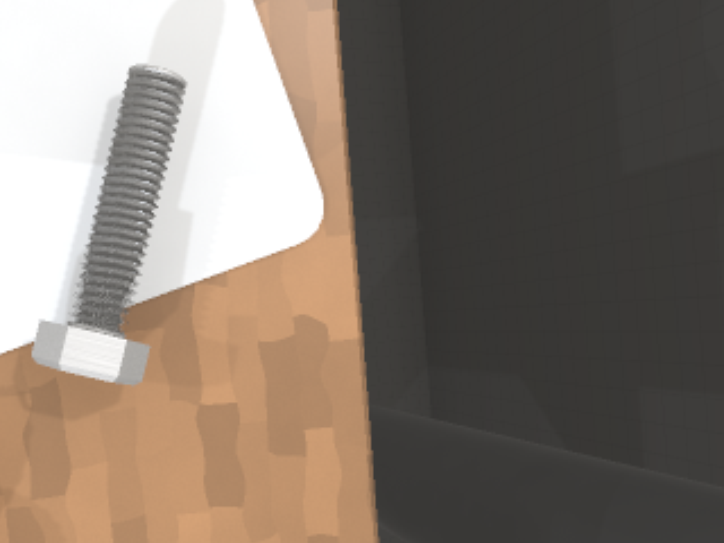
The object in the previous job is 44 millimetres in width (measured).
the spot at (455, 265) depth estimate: 912 millimetres
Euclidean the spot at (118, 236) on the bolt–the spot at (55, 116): 41 millimetres
